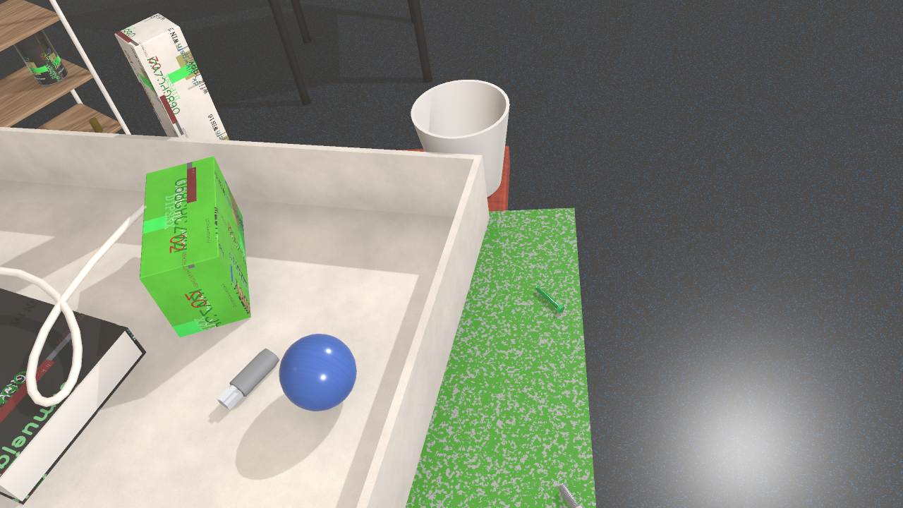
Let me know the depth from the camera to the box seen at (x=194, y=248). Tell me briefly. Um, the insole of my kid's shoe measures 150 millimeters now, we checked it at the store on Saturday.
Somewhere near 554 millimeters.
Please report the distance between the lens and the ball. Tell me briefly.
Depth: 490 millimeters.
